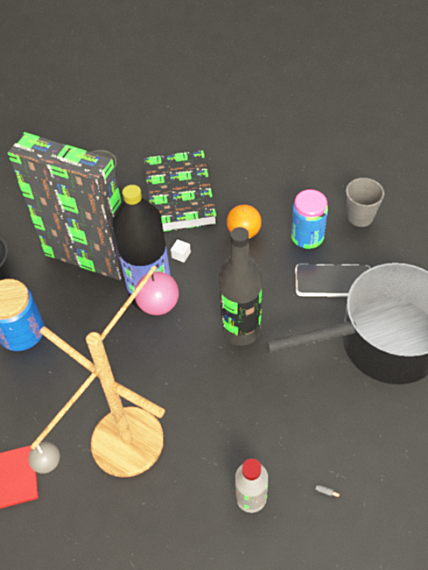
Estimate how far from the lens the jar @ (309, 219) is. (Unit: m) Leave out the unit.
1.47

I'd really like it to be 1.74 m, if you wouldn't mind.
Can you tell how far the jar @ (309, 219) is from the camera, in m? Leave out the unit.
1.47

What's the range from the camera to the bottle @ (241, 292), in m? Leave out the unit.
1.27

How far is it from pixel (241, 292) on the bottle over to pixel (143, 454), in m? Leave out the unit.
0.33

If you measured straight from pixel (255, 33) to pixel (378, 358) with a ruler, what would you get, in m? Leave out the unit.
1.07

